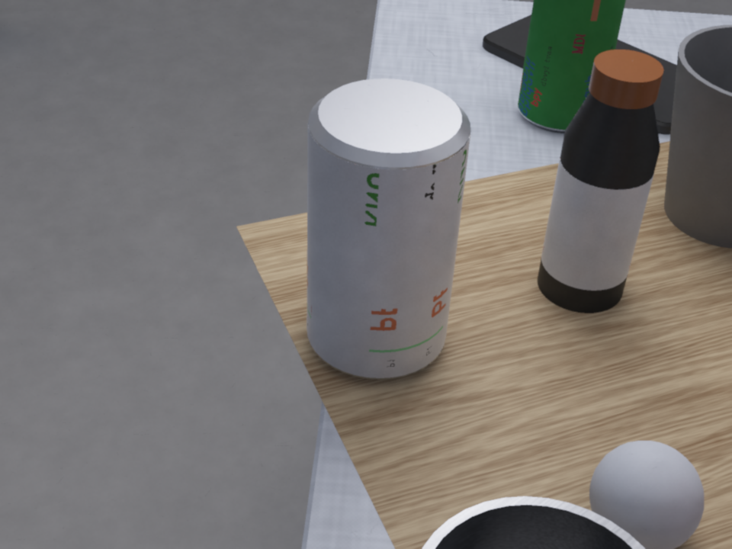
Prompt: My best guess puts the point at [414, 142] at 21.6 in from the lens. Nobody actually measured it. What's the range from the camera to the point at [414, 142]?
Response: ~15.8 in

